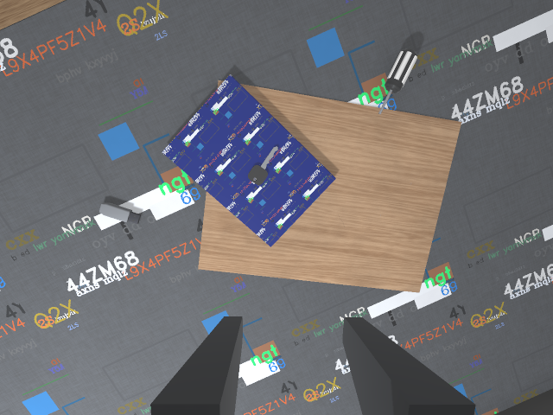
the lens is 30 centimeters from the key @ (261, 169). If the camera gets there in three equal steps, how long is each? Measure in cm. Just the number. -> 10
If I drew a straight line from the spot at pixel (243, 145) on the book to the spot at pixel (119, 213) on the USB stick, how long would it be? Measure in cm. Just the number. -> 14.1
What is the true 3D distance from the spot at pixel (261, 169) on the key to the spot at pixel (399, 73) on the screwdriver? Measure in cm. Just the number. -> 16.1
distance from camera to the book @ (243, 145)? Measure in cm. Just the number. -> 29.7
